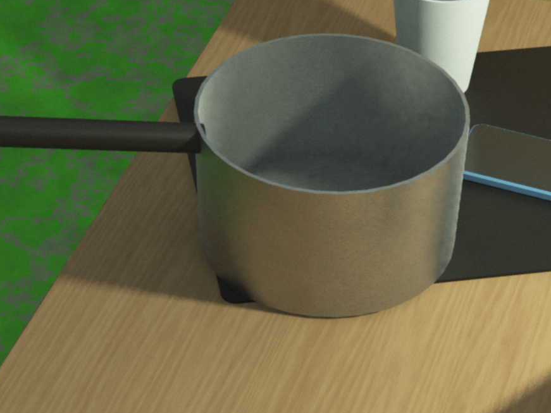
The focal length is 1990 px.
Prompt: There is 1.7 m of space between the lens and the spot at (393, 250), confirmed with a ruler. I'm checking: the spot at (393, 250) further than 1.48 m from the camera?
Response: Yes.

